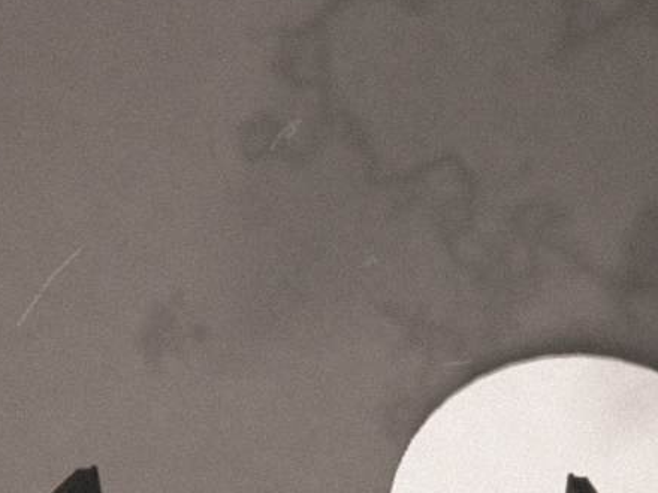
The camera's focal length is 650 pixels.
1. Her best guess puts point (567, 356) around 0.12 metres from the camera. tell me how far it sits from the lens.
Approx. 0.136 metres
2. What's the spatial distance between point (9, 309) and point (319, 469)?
Approx. 0.09 metres
